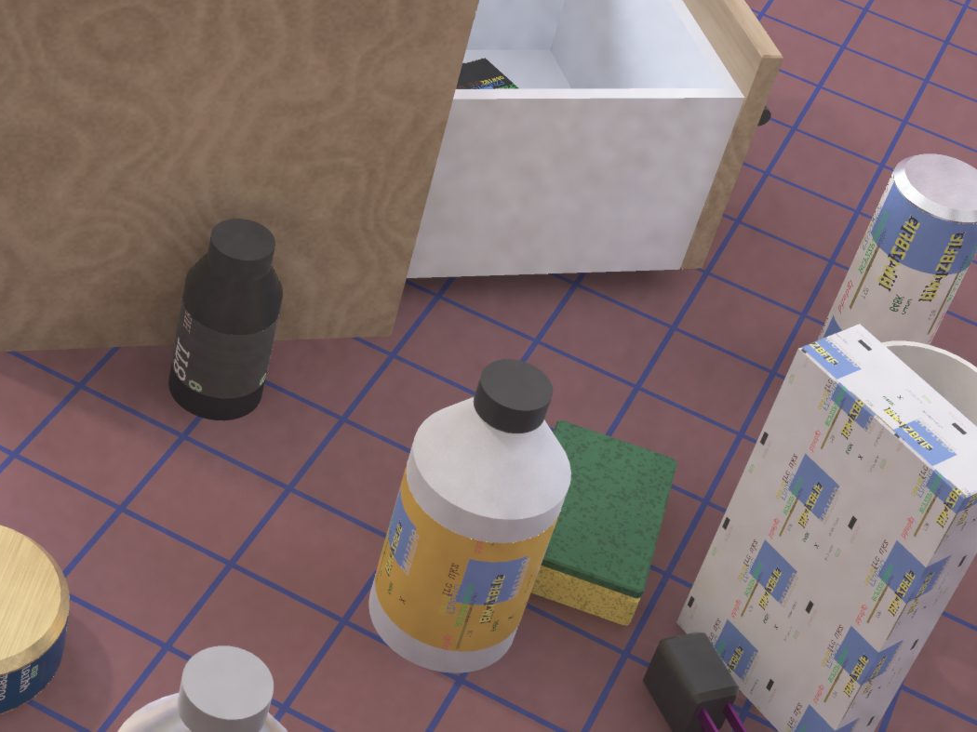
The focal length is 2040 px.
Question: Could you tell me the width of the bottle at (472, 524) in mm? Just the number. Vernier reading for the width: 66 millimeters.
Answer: 66

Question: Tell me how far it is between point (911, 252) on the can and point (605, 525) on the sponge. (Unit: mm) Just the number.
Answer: 215

